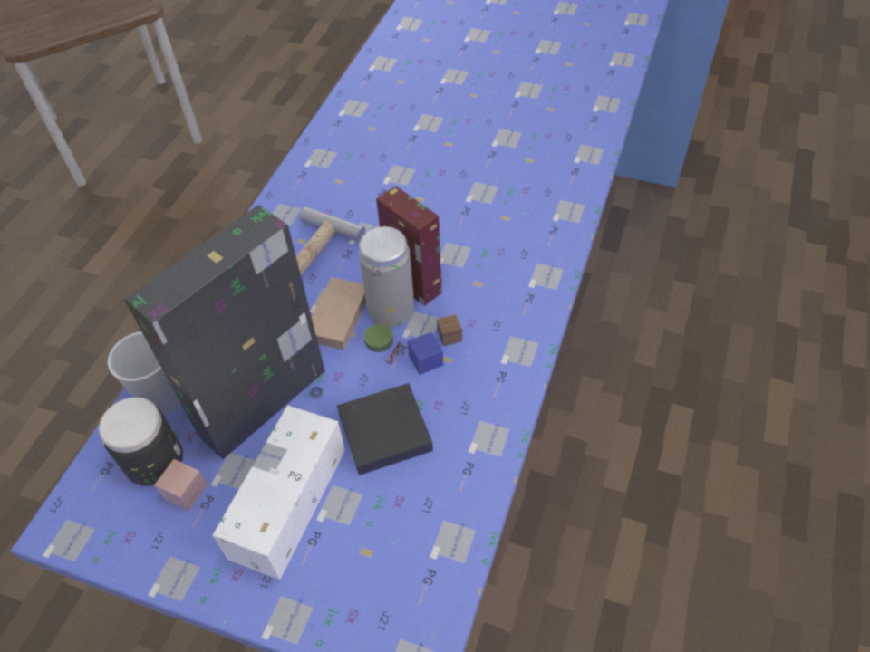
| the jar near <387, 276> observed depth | 106.7 centimeters. |
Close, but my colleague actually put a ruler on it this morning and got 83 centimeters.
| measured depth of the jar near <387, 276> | 83 centimeters. |
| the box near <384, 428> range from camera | 79.9 centimeters. |
